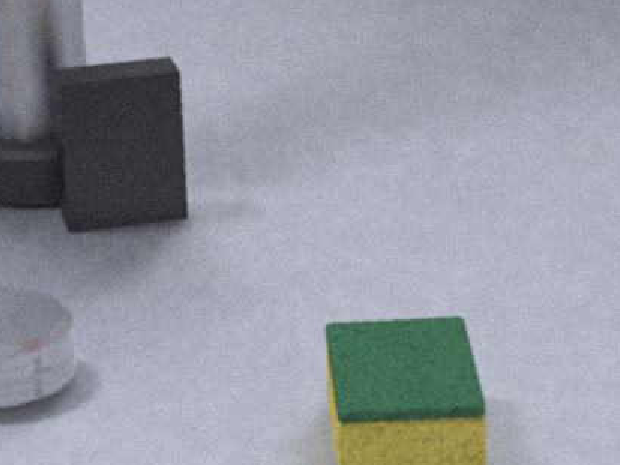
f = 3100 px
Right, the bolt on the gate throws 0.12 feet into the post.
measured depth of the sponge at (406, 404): 4.7 feet
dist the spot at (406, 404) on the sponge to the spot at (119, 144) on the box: 1.2 feet
